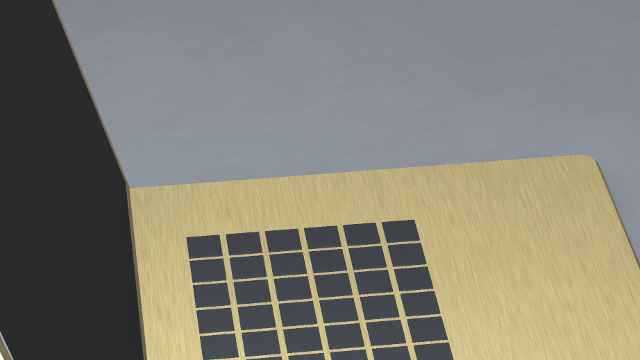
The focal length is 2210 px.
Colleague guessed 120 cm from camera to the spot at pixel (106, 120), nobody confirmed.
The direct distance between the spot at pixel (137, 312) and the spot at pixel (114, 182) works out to 7.9 cm.
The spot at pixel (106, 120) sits 116.8 cm from the camera.
